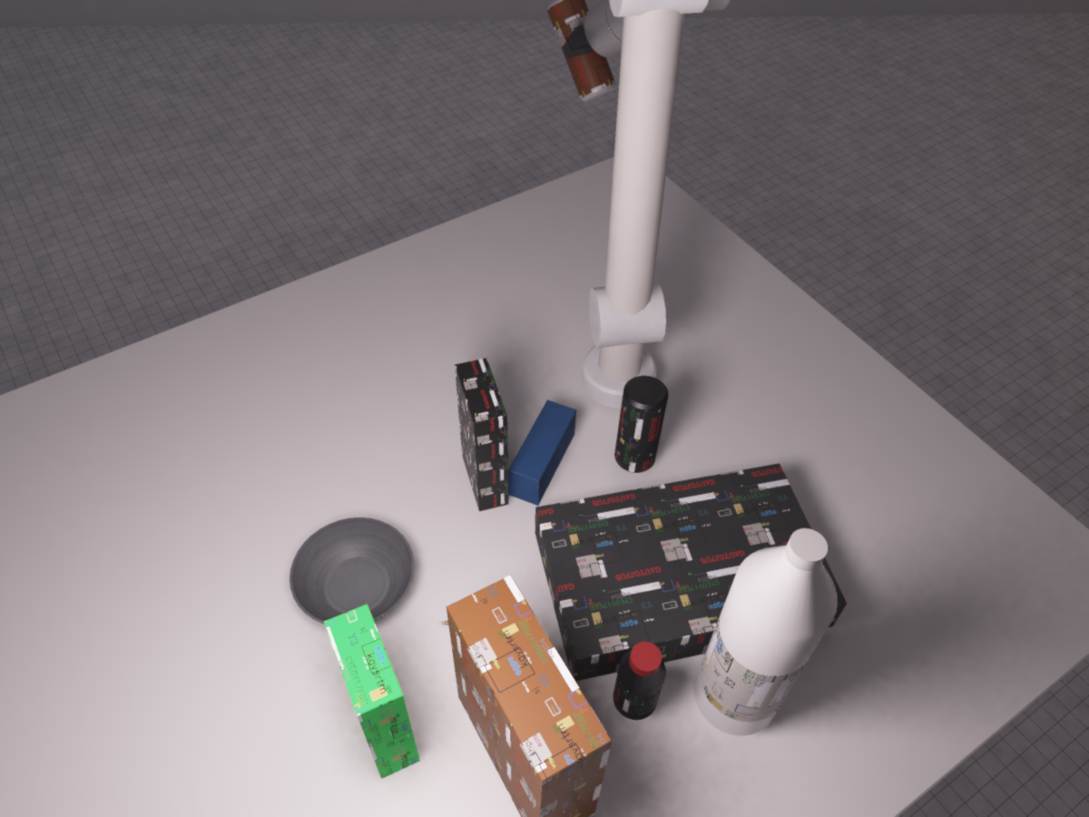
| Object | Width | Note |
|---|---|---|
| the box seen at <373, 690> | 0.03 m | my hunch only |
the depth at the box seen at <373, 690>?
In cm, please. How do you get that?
Real size ≈ 4.1 cm
Edge pixels: (351, 700), (397, 682)
Size in pixels = √((397 - 351)² + (700 - 682)²) = 49 px
Focal length ≈ 890 px
Distance from the camera = focal length · real size / size in pixels = 890 · 4.1 / 49 = 74.5 cm
